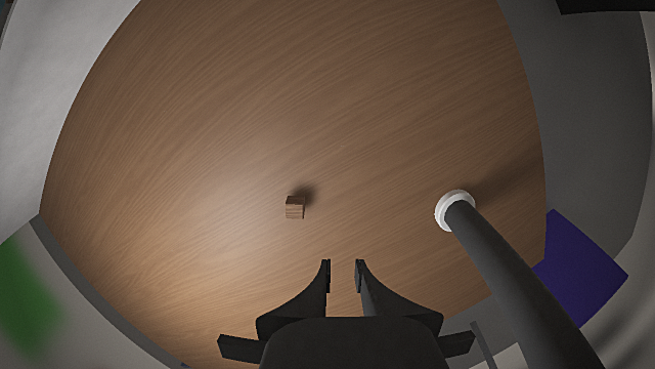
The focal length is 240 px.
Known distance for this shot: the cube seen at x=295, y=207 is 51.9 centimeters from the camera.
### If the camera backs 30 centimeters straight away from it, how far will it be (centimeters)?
81.9

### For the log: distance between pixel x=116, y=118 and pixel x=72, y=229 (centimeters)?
68.7

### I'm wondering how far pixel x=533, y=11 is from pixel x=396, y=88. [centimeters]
211

